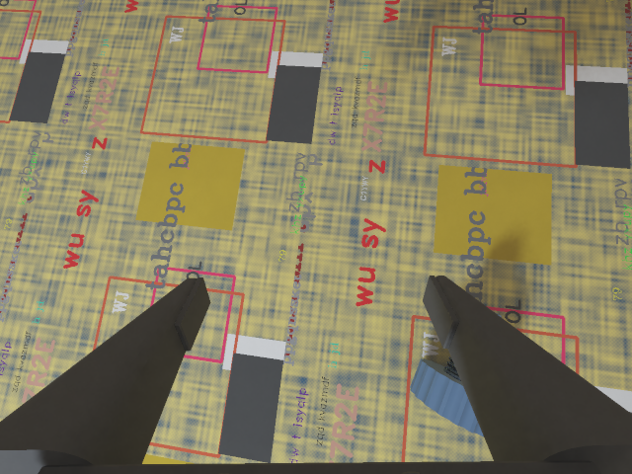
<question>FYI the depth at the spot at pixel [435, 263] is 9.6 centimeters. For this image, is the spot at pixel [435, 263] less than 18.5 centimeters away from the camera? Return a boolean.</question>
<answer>true</answer>
